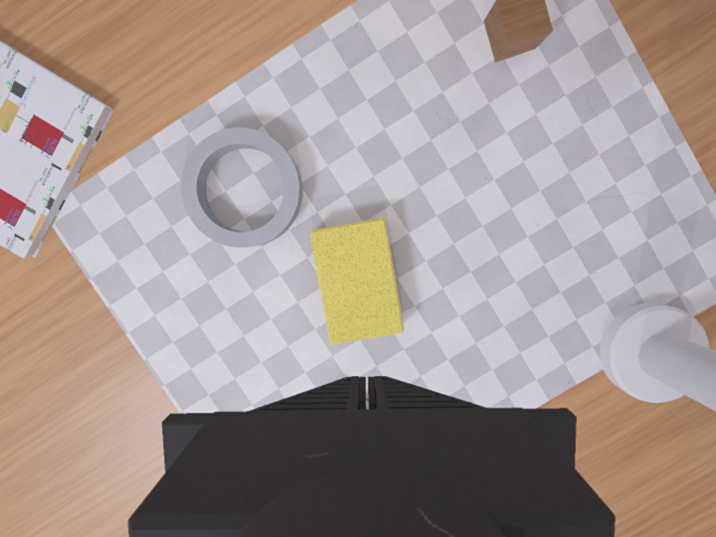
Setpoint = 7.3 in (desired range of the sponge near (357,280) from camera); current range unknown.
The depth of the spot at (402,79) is 15.5 in.
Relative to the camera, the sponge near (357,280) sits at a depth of 15 in.
